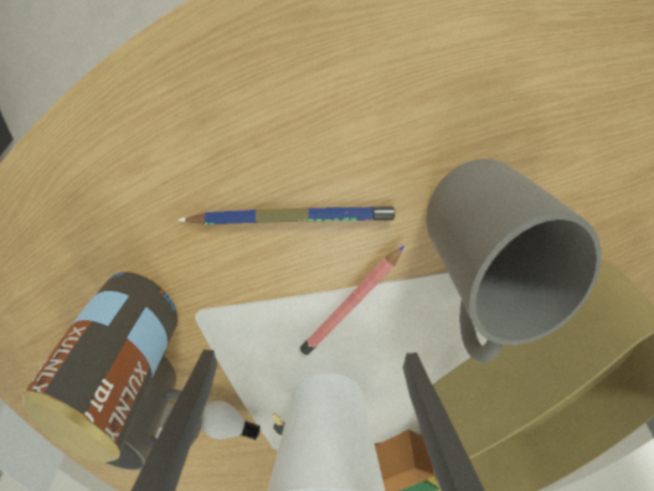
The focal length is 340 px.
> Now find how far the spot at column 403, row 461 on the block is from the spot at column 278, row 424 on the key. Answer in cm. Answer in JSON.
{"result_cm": 13}
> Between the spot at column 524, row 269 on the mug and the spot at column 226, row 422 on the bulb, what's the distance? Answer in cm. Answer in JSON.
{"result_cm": 26.1}
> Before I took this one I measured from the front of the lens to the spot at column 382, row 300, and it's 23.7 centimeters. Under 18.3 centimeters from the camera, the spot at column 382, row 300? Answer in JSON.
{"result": false}
